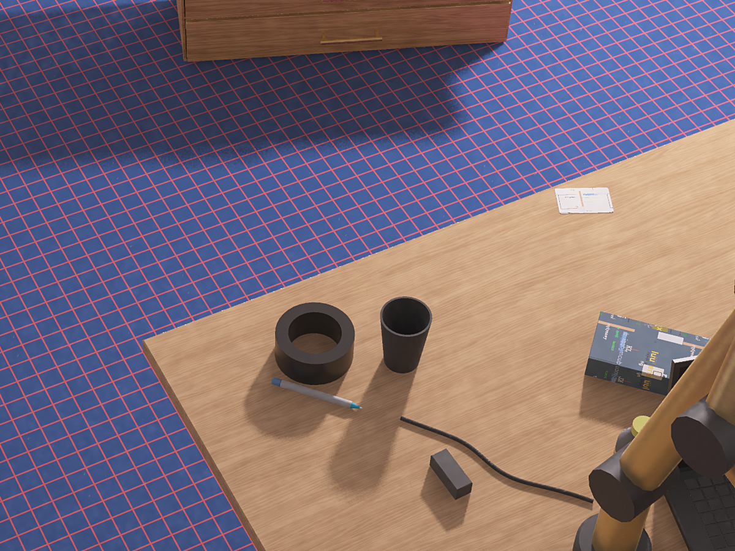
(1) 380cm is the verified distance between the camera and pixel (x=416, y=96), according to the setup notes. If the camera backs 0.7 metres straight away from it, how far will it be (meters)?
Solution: That comes to 4.5 metres.
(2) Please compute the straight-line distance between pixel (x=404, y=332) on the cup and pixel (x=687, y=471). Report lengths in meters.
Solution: Straight line: 0.44 metres.
